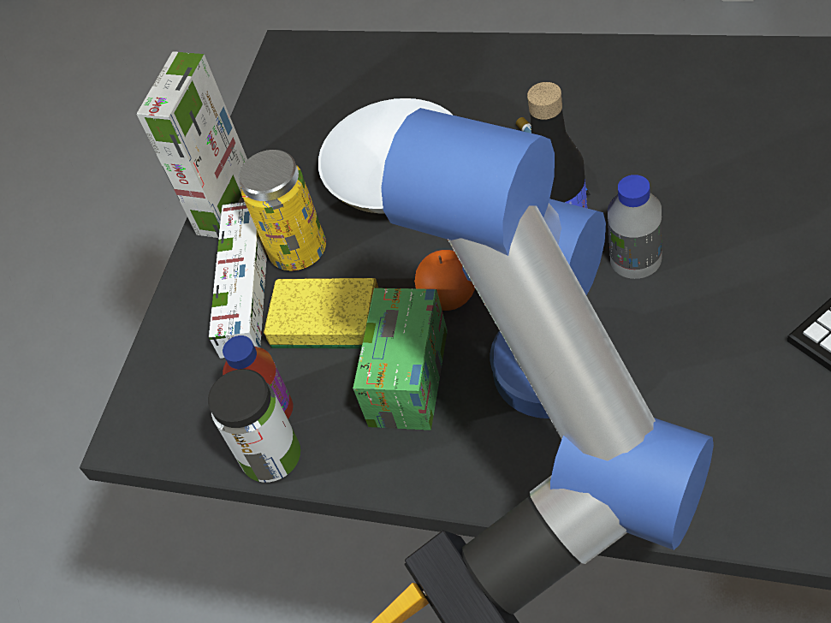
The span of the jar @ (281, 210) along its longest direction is 0.14 meters.
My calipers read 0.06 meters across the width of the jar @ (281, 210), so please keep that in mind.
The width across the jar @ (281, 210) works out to 0.06 meters.
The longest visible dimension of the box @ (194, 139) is 0.16 meters.
